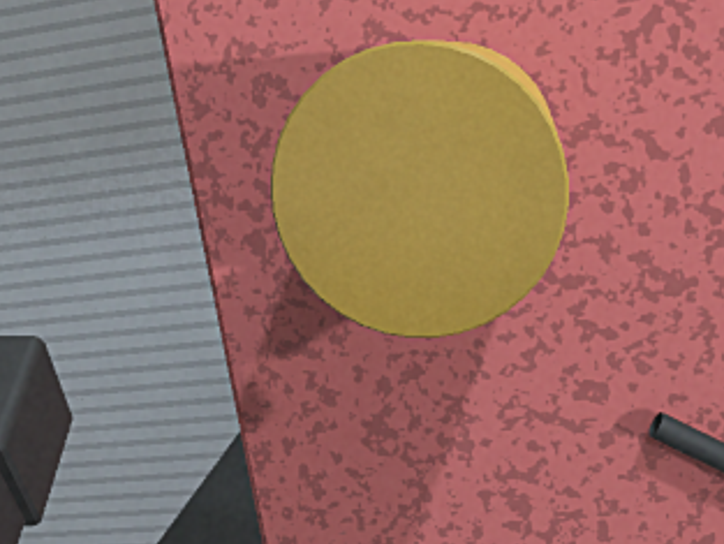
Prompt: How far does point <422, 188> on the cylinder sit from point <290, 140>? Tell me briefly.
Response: Around 2.1 cm, point to point.

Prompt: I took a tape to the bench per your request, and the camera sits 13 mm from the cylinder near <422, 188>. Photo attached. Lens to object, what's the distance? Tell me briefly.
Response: Roughly 12.8 cm. The 13 mm figure must have the wrong number or unit.

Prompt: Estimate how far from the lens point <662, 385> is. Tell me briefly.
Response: I'd estimate 19 cm.

